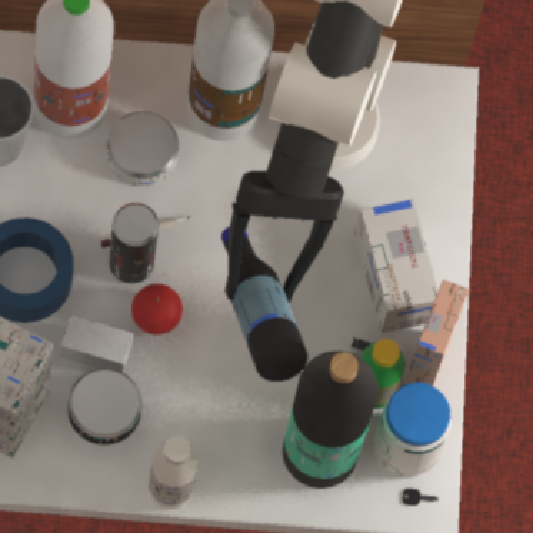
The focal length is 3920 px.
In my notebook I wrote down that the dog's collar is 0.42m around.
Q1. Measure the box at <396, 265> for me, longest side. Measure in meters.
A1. approximately 0.14m

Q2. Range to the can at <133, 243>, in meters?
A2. approximately 4.46m

